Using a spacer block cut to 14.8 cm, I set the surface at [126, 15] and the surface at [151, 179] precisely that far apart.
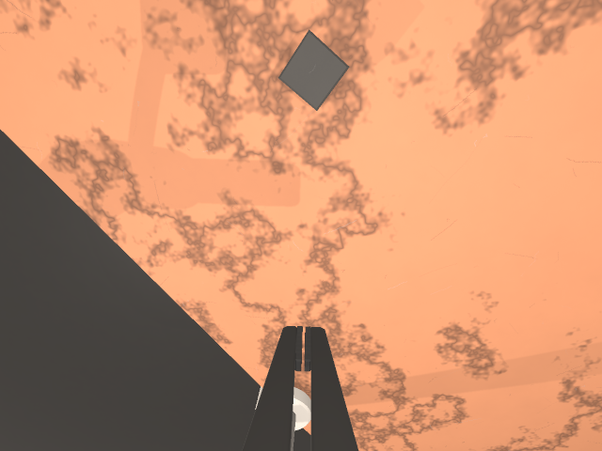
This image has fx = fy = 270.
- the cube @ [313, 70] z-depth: 20.9 cm
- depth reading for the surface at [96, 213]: 32.6 cm
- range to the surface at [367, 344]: 37.7 cm
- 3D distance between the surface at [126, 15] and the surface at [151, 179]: 14.8 cm
